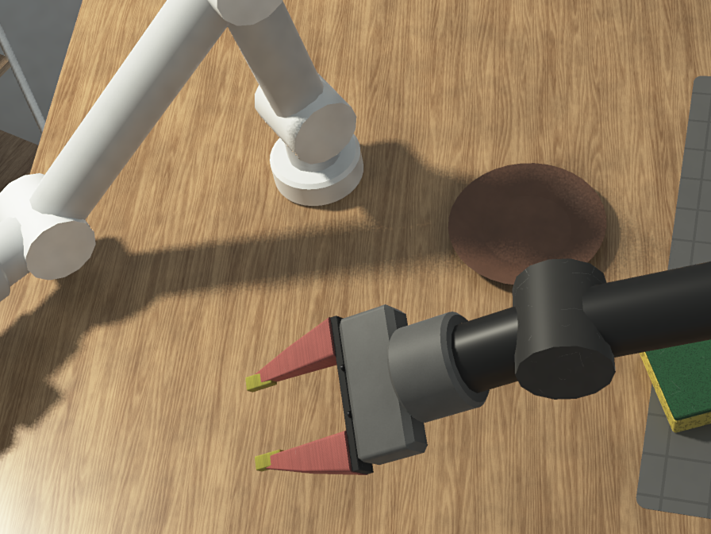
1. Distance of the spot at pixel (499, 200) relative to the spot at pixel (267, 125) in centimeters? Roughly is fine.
roughly 29 centimetres
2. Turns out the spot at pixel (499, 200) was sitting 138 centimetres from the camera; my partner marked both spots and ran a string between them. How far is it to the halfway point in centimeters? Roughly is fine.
69 centimetres
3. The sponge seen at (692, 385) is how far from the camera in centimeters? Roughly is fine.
roughly 119 centimetres
